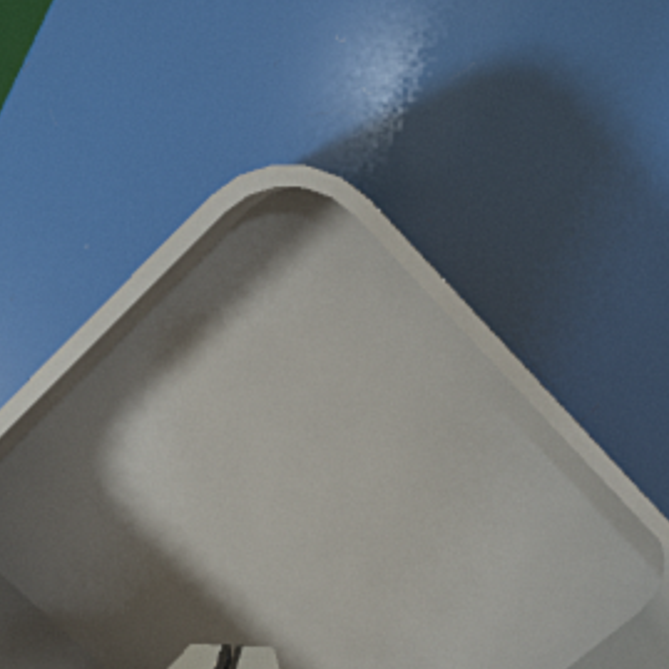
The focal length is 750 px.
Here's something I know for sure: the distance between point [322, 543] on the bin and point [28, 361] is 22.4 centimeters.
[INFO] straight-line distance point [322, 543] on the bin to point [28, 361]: 22.4 centimeters
